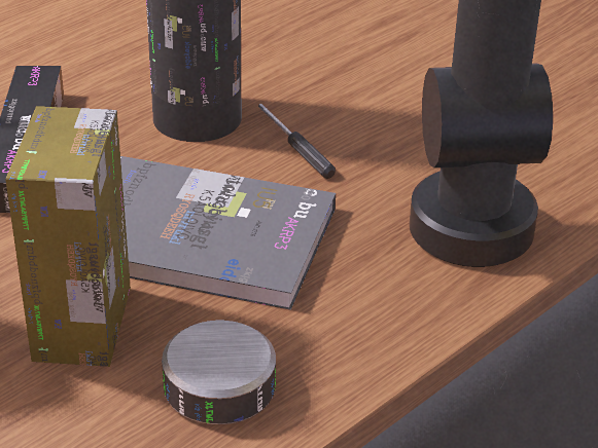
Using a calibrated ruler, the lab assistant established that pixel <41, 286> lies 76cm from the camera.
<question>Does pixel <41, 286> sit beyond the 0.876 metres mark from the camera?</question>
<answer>no</answer>
